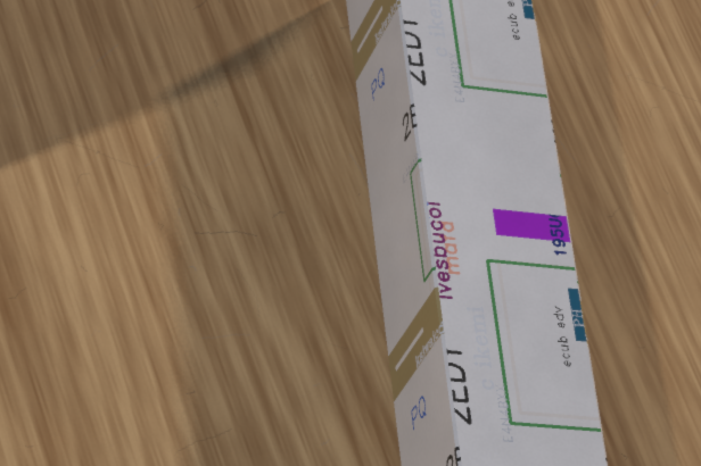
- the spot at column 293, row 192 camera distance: 83.8 cm.
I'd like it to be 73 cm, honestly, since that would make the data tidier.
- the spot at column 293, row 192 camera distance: 83.8 cm.
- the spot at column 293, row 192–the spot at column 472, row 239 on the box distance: 6.7 cm.
